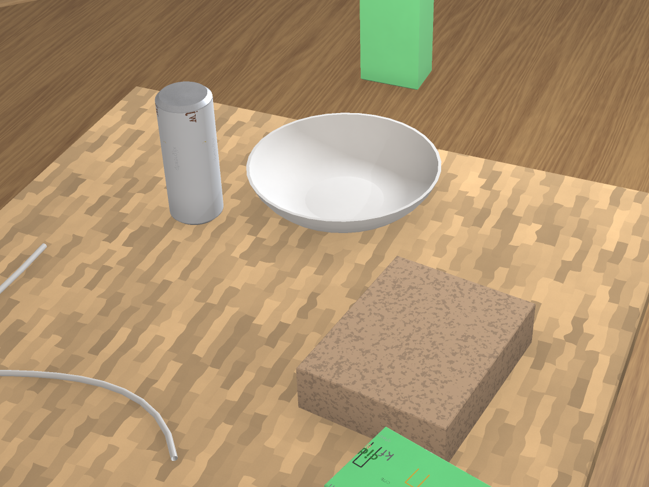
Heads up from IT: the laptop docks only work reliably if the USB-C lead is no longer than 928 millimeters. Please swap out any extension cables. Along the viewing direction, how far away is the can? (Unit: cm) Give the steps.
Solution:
Physical size ≈ 14.0 cm
Edges: (181, 81), (200, 224)
Apparent size = √((200 - 181)² + (224 - 81)²) = 144 px
Focal length ≈ 1170 px
Depth = focal length × physical size / apparent size = 1170 × 14.0 / 144 = 113.8 cm
